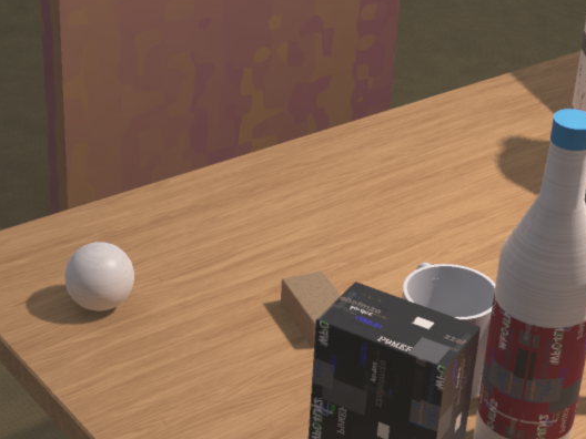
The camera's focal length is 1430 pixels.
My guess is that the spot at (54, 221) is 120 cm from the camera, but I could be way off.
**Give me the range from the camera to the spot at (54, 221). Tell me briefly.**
Looks like 141 cm.

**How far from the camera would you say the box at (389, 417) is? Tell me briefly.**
99.2 cm.

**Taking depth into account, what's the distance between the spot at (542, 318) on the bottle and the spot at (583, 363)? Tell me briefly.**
Approximately 6.8 cm.

